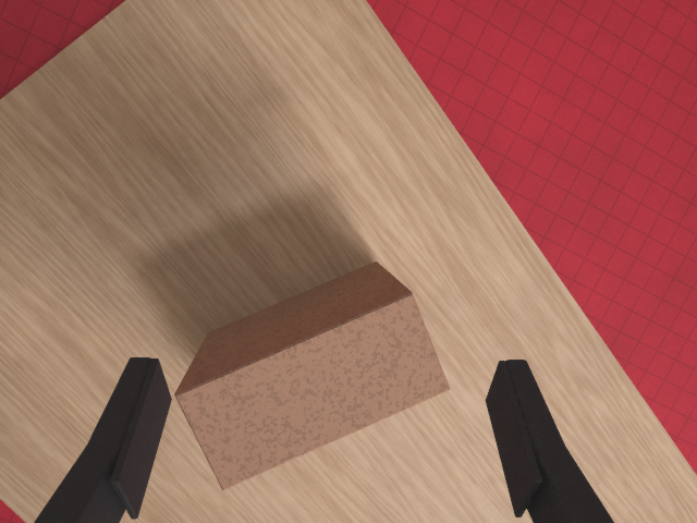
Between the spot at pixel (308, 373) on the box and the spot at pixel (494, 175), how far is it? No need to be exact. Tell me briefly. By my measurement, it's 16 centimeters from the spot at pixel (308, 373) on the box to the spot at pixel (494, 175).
From what you told me, 16 centimeters.
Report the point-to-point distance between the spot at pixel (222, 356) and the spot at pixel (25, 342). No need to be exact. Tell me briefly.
Straight line: 13 centimeters.
